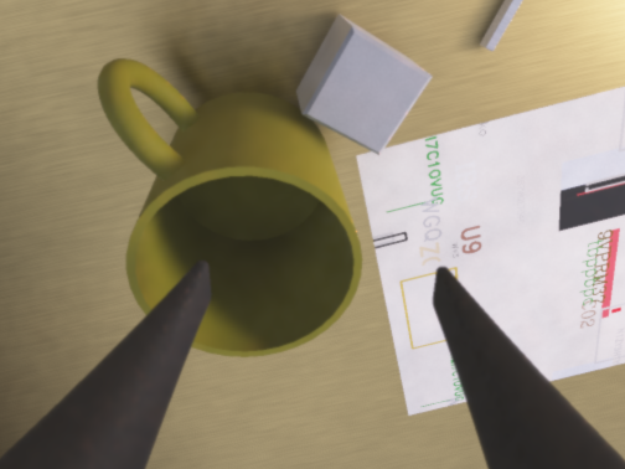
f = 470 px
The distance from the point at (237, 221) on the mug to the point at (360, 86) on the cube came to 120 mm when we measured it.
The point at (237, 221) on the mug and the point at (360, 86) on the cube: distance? 120 mm
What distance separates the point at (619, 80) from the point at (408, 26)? Straight line: 134 mm.
